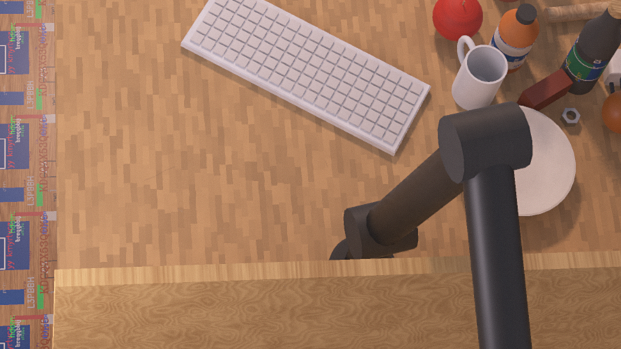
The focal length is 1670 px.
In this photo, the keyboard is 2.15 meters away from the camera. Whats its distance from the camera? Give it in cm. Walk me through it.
Distance = 215.0 cm (given)
Answer: 215.0 cm
